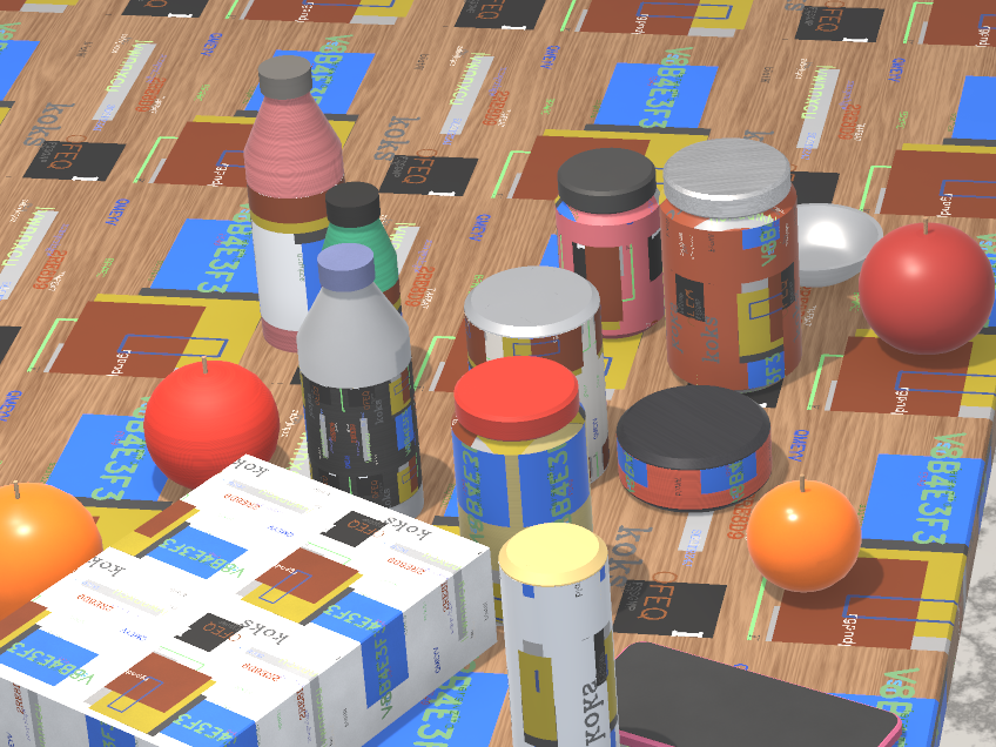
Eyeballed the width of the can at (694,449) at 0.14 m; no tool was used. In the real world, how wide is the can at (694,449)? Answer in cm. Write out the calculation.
Depth ≈ 236.2 cm
Edge pixels: (617, 449), (771, 449)
Span in the image = 771 − 617 = 154 px
Focal length ≈ 4330 px
Actual span = depth × span in the image ÷ focal length = 236.2 × 154 ÷ 4330 = 8.4 cm
